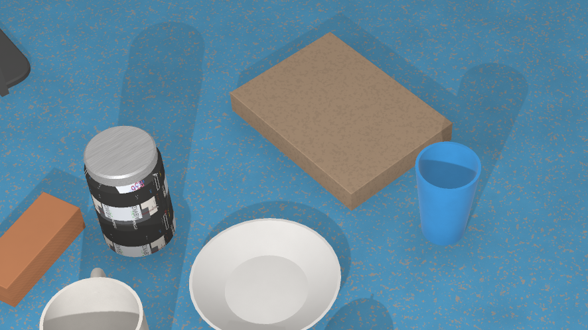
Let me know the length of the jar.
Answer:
138mm
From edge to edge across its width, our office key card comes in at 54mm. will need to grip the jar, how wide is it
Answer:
72mm
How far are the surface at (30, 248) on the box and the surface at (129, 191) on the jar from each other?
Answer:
133mm
